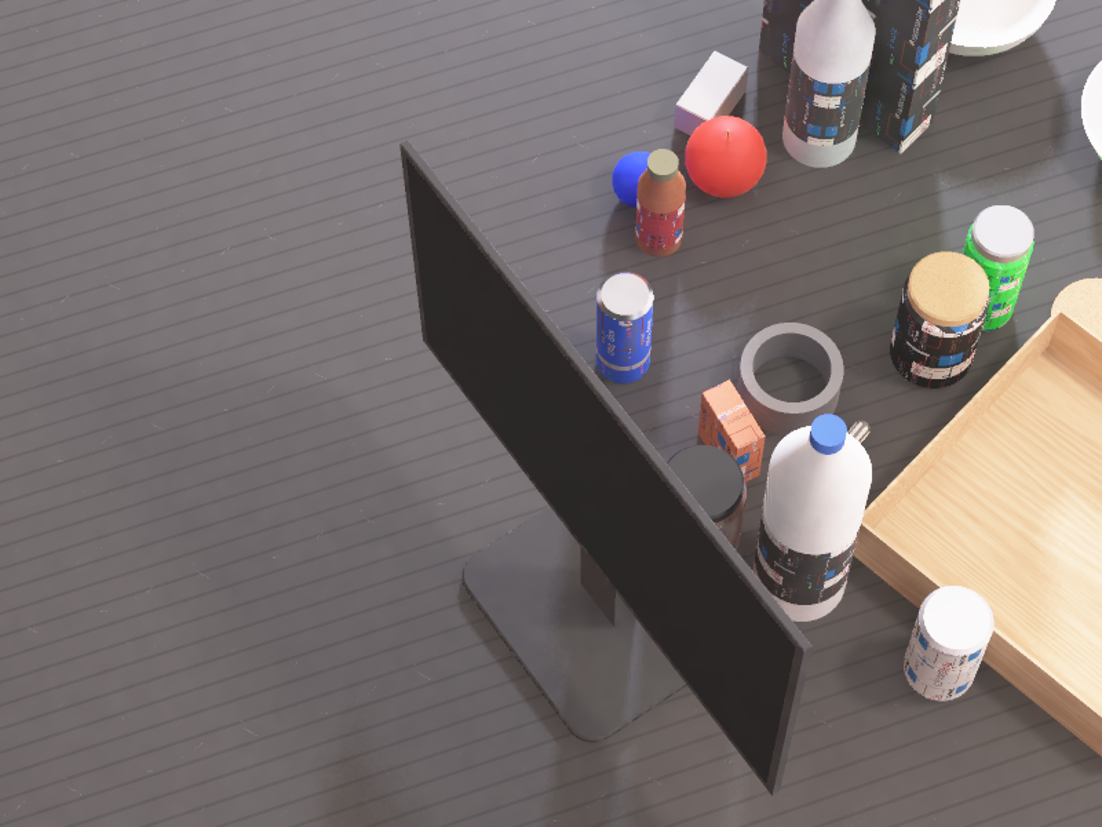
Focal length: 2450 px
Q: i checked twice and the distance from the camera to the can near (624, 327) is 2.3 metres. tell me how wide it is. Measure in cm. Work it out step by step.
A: Distance from the camera: about 230.0 cm (from the question)
Opposite edges: (597, 327), (650, 327)
Size in pixels = 650 - 597 = 53 px
Actual size = distance from the camera * size in pixels / focal length = 230.0 * 53 / 2450 = 5.0 cm
